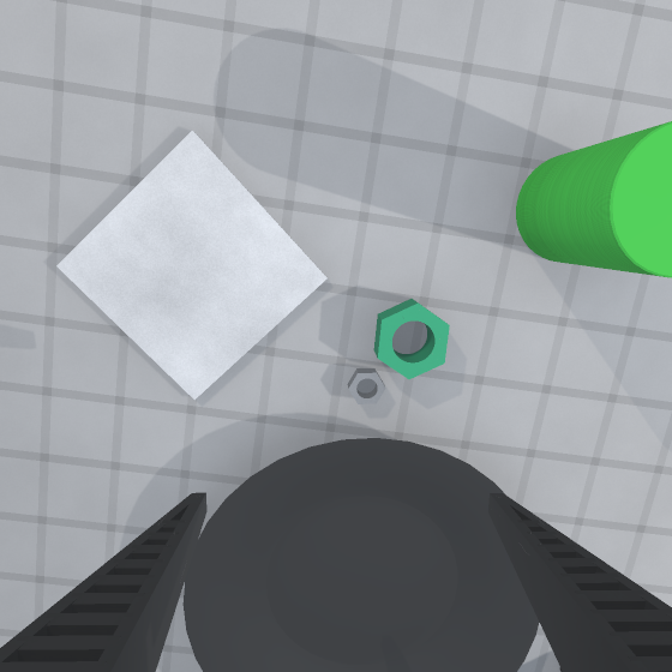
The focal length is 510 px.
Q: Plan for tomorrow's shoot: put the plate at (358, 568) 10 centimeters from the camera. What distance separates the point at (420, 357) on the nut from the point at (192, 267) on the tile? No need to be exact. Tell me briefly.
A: About 12 centimeters.
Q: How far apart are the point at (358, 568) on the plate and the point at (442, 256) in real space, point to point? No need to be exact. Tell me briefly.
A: Approximately 17 centimeters.
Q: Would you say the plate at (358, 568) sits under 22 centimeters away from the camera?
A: no
